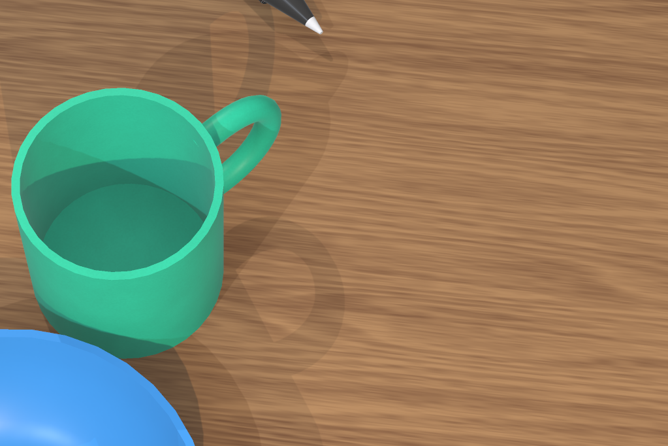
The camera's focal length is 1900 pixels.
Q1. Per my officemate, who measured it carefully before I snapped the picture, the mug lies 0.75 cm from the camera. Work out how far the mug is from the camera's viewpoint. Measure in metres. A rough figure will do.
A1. It looks closer to 0.75 m, so I'd double-check that 0.75 cm.

